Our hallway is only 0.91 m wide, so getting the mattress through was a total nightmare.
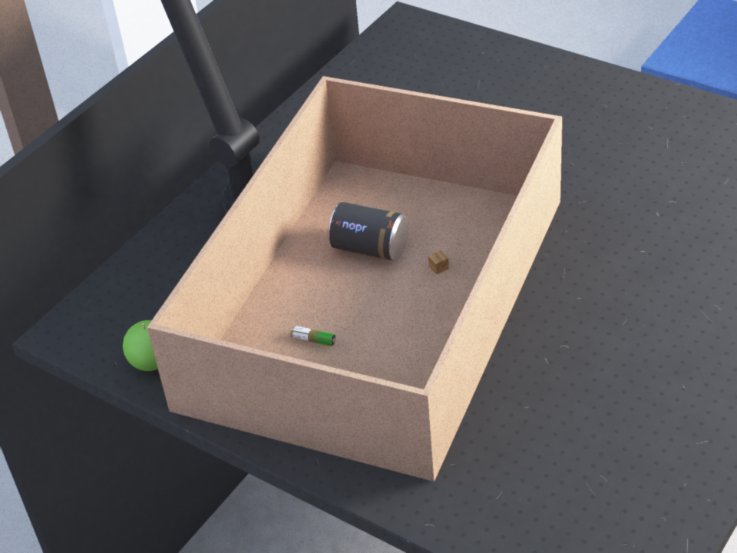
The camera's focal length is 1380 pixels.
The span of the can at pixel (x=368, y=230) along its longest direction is 0.12 m.
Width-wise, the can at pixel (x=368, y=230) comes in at 0.07 m.
